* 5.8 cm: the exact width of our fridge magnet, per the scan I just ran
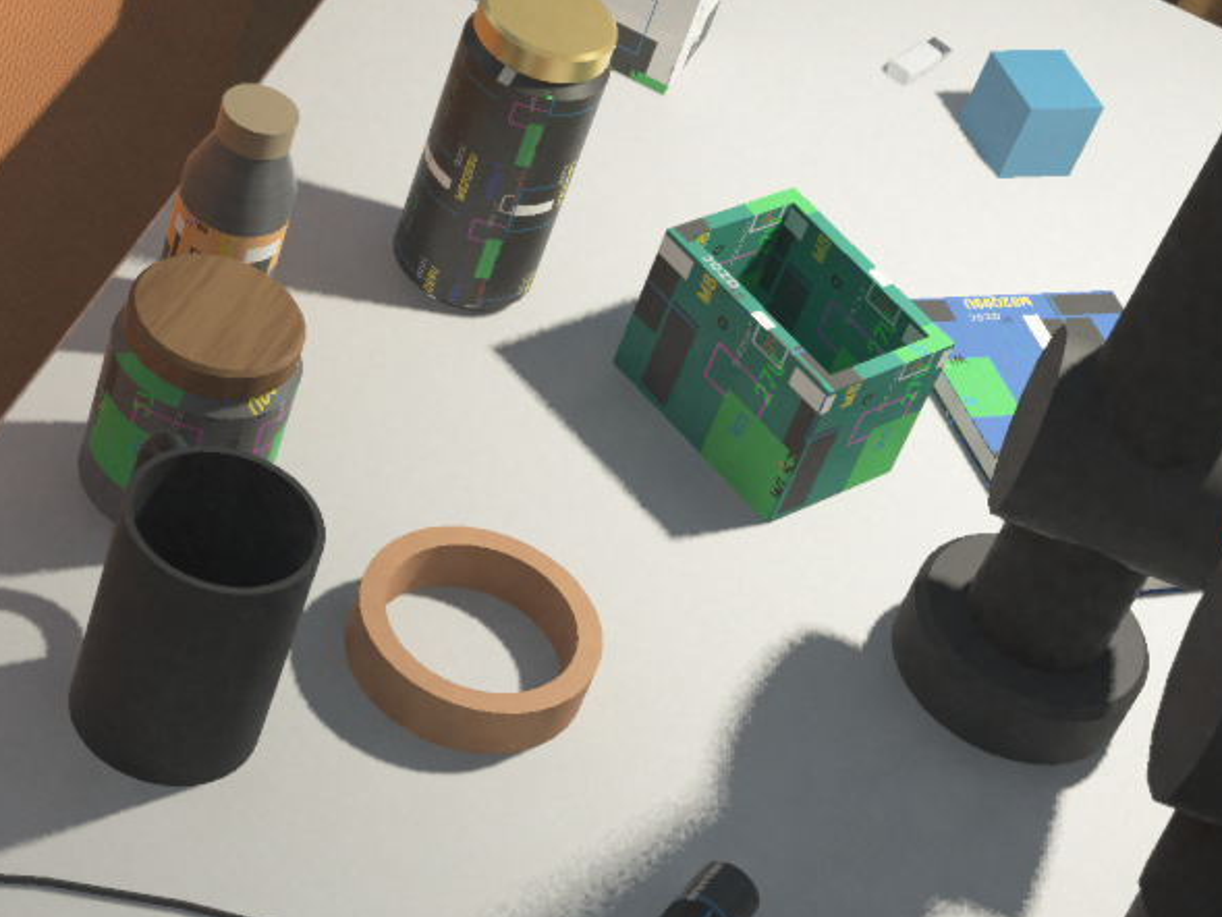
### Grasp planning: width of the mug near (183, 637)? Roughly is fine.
7 cm.

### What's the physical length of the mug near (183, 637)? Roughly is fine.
12 cm.

